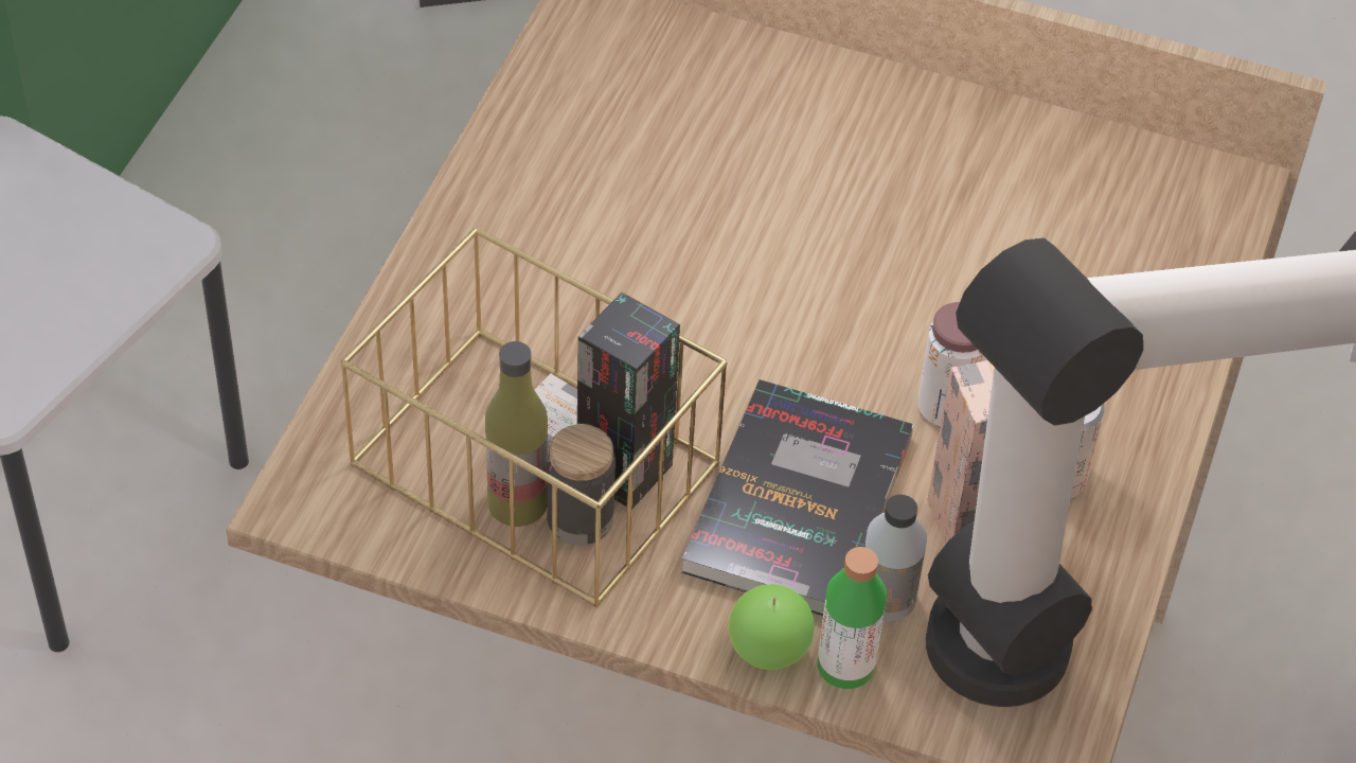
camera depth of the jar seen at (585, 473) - 2.57 meters.
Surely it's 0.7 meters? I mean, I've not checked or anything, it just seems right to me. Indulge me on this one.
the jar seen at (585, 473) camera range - 2.57 meters.
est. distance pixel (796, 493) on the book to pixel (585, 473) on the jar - 0.24 meters.
